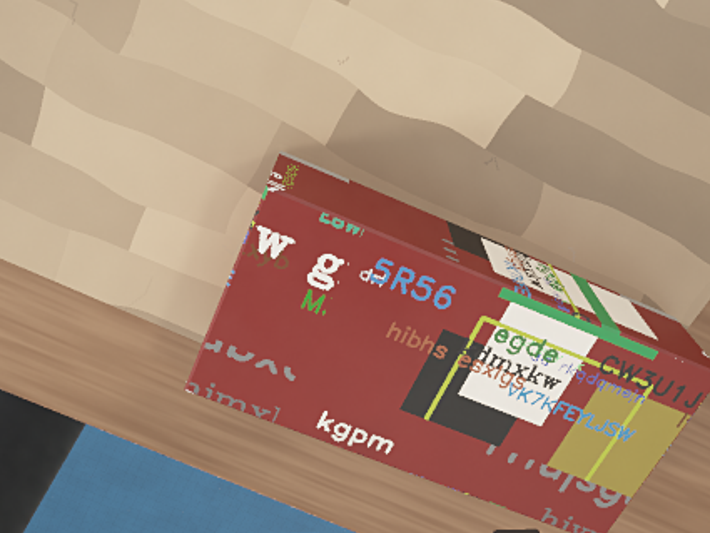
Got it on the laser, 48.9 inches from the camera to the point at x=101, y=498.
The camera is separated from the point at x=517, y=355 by 8.3 inches.
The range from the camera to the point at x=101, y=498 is 48.9 inches.
